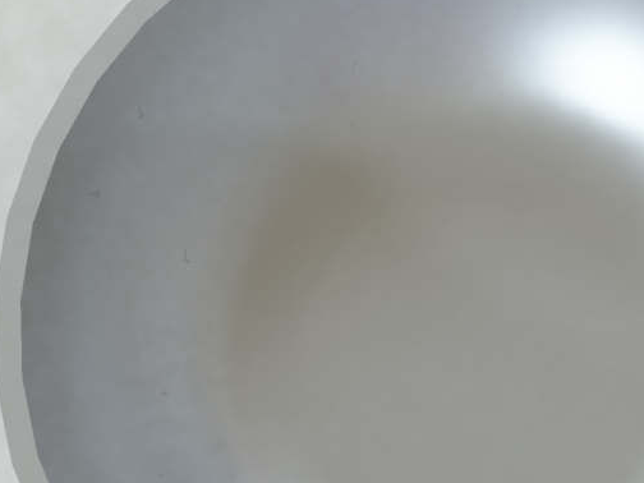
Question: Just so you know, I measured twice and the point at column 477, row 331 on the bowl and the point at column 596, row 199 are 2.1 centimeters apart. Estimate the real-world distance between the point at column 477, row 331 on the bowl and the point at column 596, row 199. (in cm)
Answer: 2.1 centimeters

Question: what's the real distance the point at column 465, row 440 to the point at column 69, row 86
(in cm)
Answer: 6.2 centimeters

